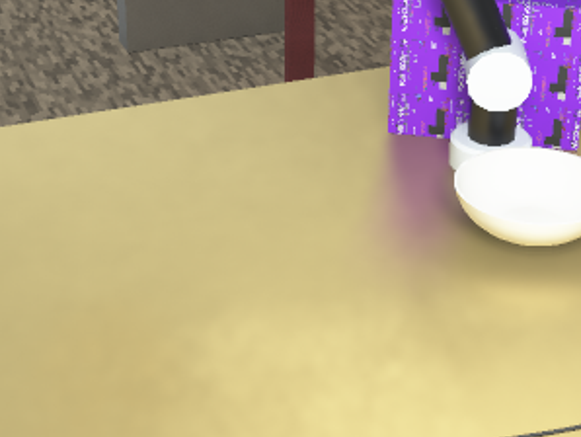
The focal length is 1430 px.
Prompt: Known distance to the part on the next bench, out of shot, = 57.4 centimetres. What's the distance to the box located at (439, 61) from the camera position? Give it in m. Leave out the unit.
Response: 1.5

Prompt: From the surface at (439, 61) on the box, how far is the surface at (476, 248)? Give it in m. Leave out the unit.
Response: 0.25

